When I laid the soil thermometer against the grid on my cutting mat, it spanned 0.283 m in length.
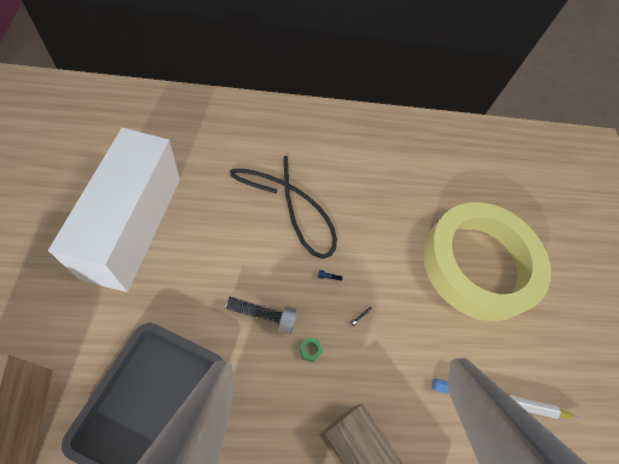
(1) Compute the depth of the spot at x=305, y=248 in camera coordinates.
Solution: 0.361 m
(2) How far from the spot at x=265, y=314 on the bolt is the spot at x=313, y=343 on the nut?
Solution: 0.045 m
